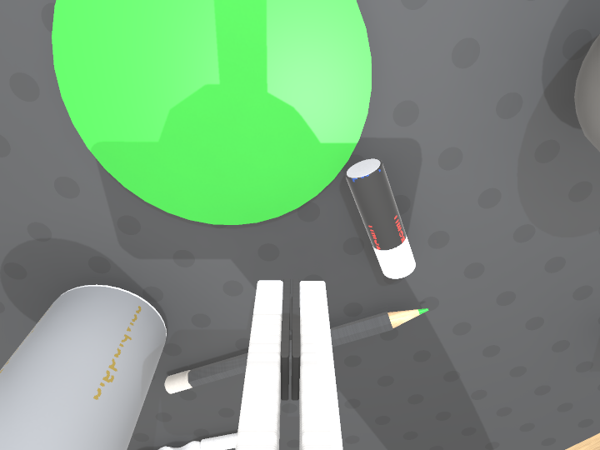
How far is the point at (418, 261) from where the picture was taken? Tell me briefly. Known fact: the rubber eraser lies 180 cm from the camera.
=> The point at (418, 261) is at a depth of 16.8 cm.
